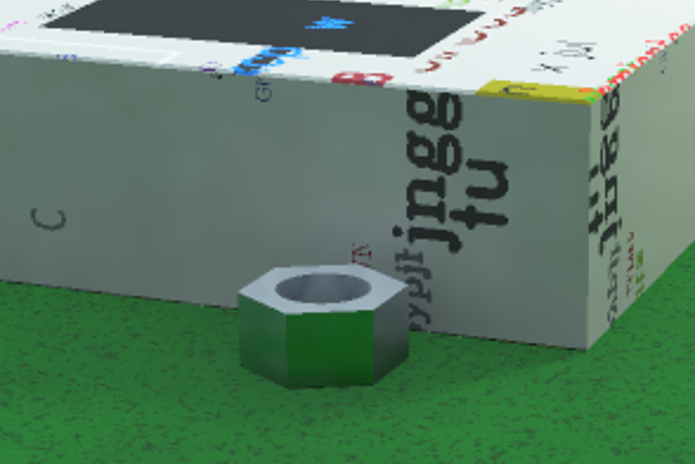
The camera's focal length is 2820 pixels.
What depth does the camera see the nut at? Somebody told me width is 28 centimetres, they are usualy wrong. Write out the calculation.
Actual span ≈ 3.6 cm
Endpoints: (239, 326), (407, 326)
Span in the image = 407 − 239 = 168 px
Distance from the camera = focal length × actual span / span in the image = 2820 × 3.6 / 168 = 60.4 cm
